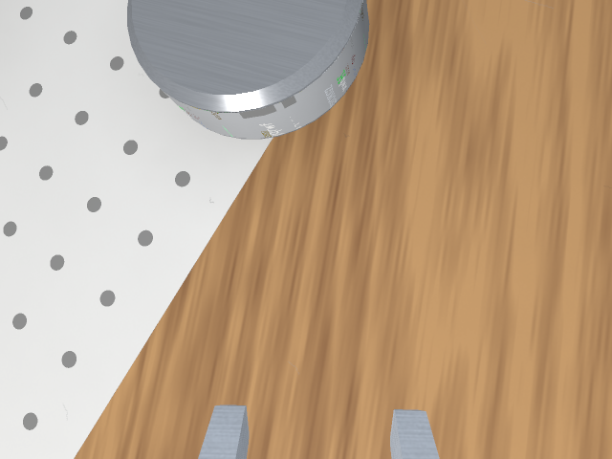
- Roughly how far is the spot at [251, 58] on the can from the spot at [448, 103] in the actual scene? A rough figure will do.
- 7 centimeters
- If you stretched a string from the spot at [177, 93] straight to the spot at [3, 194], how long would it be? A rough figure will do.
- 10 centimeters
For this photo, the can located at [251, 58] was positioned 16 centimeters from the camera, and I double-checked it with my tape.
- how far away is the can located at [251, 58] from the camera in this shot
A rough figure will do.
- 16 centimeters
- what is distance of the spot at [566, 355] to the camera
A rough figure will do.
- 16 centimeters
